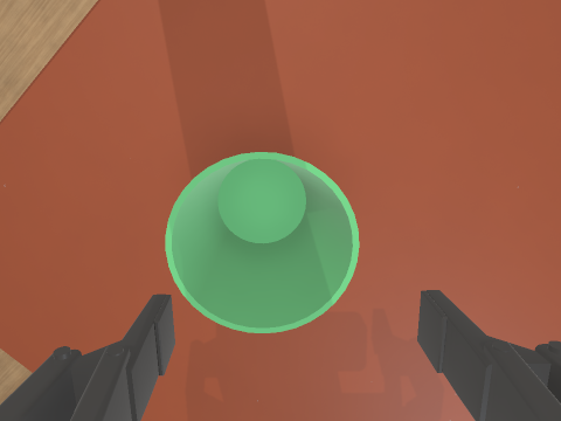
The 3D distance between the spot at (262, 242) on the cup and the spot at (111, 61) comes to 15 cm.
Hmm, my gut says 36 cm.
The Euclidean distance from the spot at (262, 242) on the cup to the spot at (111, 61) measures 15 cm.
